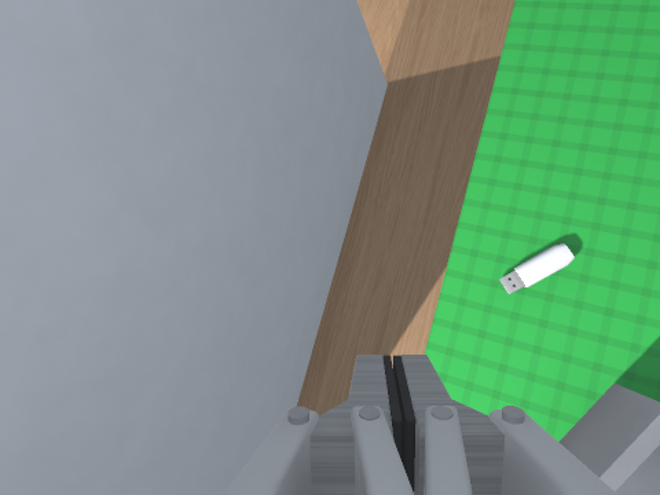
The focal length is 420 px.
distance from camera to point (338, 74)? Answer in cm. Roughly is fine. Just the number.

87

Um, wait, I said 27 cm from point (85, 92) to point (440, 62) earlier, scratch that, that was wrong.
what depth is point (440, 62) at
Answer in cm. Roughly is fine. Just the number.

112

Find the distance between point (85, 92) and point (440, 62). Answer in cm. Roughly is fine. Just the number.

96

